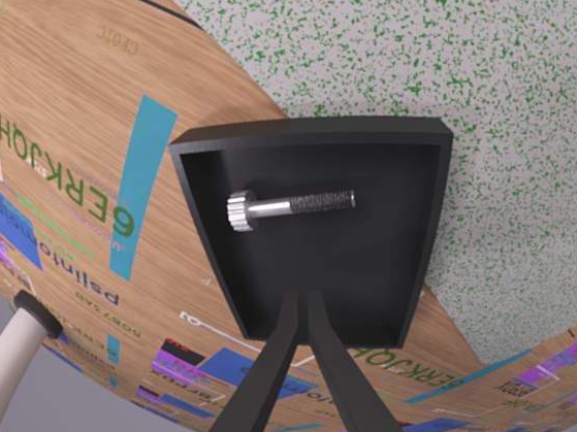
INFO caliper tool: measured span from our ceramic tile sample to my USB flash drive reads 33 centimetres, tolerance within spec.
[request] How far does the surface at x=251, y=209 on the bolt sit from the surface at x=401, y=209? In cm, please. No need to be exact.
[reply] 5
